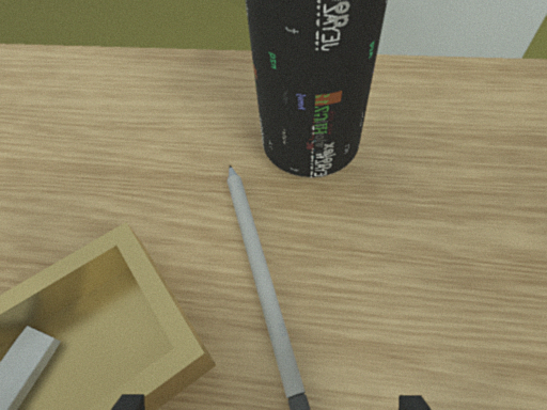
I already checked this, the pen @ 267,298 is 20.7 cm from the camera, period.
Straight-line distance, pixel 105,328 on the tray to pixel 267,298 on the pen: 8.9 cm.
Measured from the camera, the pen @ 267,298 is 20.7 cm away.
